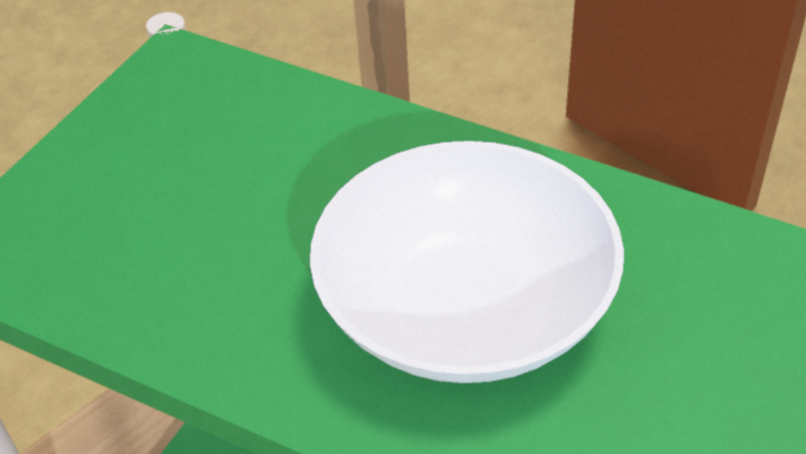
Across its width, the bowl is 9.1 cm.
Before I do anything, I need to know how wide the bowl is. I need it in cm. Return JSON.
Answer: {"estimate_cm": 9.1}
